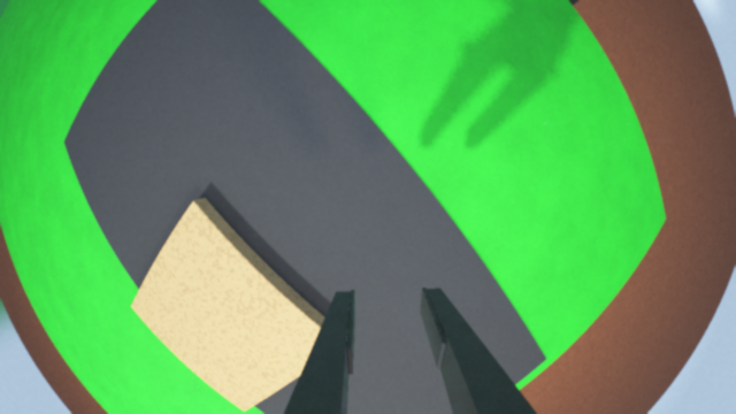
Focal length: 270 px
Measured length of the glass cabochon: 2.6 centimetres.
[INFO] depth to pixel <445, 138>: 21.7 centimetres
